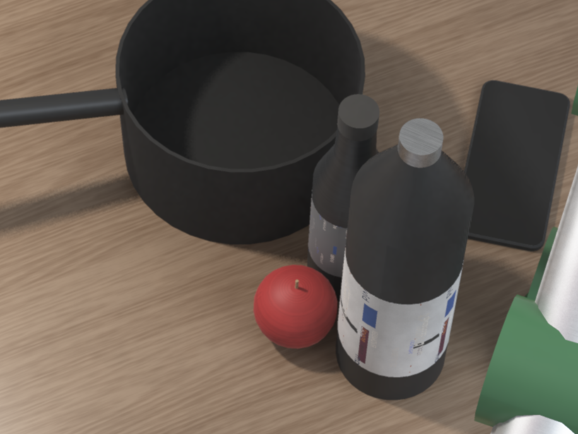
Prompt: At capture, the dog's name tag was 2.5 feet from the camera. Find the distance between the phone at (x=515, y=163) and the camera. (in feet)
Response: 6.2

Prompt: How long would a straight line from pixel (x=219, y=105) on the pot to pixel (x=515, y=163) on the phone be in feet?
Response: 0.8

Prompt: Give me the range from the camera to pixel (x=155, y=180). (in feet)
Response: 5.9

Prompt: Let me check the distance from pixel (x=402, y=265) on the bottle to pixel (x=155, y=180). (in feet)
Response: 1

